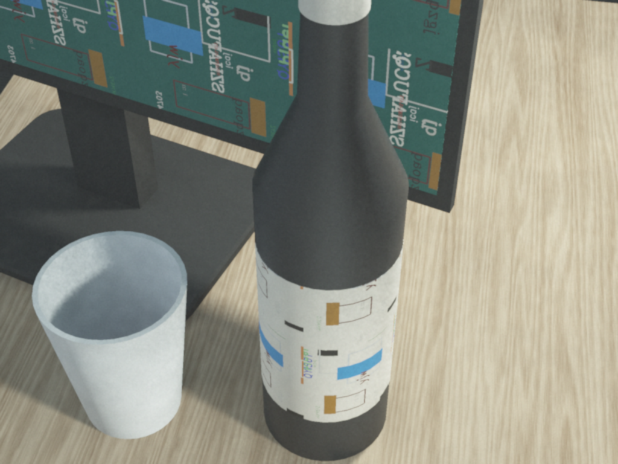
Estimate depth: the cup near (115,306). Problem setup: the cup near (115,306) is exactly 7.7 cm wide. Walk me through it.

Real span = 7.7 cm (given)
Opposite edges: (61, 363), (185, 301)
Span in pixels = √((185 − 61)² + (363 − 301)²) = 139 px
Focal length ≈ 980 px
Distance = focal length × real span ÷ span in pixels = 980 × 7.7 ÷ 139 = 54.3 cm
